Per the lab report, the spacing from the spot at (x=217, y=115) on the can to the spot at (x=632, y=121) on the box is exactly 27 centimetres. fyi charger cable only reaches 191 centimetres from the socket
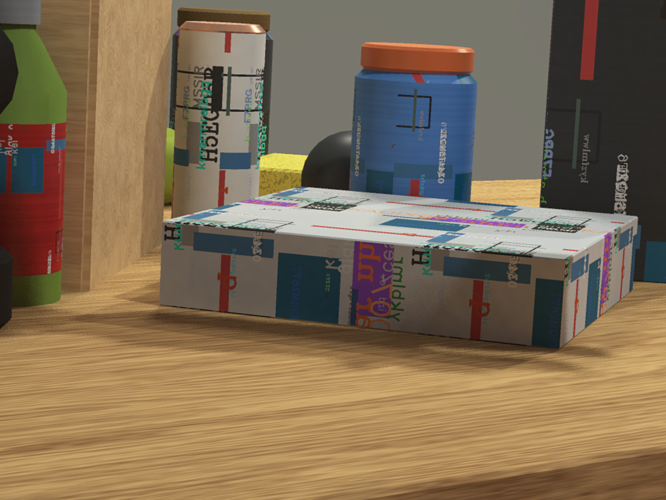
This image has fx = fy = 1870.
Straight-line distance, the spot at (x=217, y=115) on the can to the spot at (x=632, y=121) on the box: 27 centimetres.
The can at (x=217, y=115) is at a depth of 123 centimetres.
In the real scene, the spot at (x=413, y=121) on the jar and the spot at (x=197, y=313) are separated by 25 centimetres, point to point.
